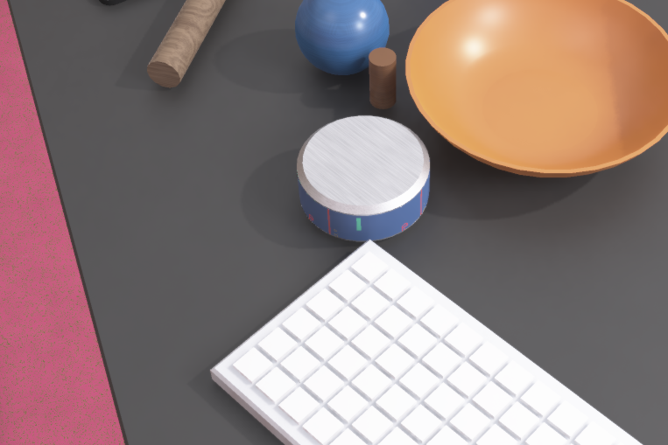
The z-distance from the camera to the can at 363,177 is 72.4 cm.
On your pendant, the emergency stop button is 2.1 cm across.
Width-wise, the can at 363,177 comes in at 8.2 cm.
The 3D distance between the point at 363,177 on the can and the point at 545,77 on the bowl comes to 18 cm.
